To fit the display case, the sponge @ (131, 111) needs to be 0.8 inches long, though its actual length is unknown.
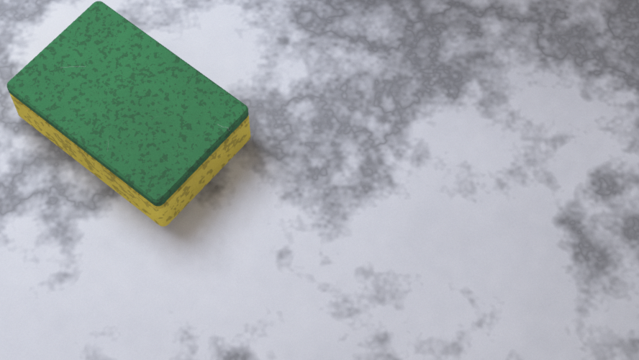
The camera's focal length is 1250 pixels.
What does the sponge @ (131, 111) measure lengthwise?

Along its longest axis, the sponge @ (131, 111) measures 4.1 inches.

